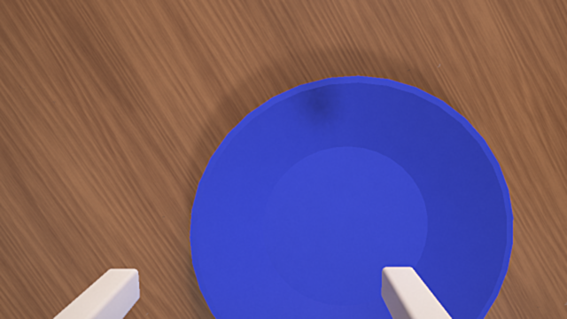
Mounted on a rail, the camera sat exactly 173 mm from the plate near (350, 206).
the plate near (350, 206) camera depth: 173 mm
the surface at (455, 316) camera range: 167 mm
